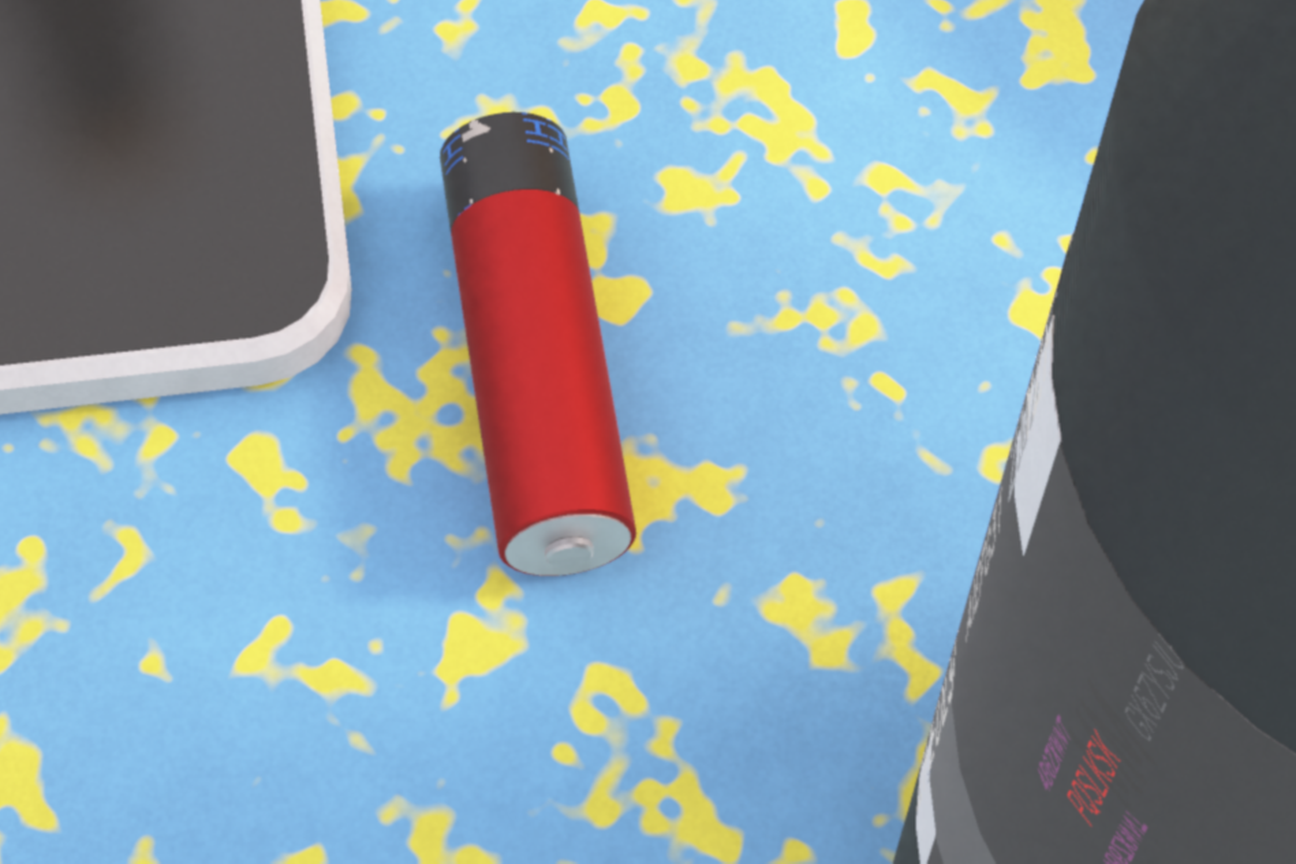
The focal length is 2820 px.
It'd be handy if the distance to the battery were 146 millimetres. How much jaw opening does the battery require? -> 14 millimetres
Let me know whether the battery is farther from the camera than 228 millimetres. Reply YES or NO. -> YES
